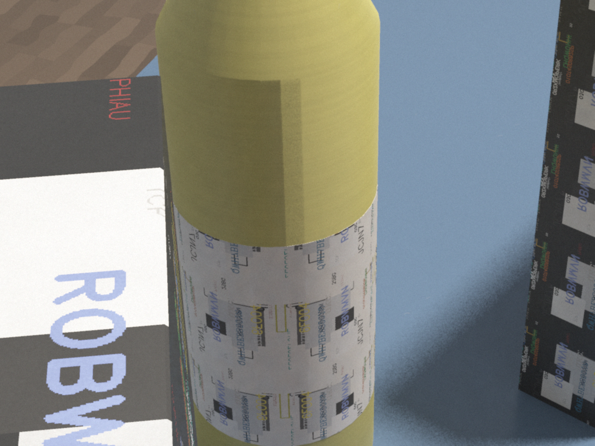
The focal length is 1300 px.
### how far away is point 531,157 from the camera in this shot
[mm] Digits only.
841

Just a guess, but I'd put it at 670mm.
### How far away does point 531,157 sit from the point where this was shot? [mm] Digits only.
841

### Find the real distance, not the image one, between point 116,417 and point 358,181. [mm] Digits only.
286

